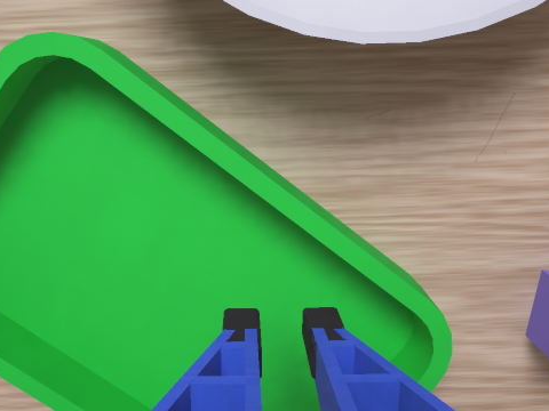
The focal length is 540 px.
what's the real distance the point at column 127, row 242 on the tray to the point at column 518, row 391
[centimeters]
18 centimeters.
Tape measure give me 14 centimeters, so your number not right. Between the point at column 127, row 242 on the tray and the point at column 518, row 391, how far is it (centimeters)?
14 centimeters.
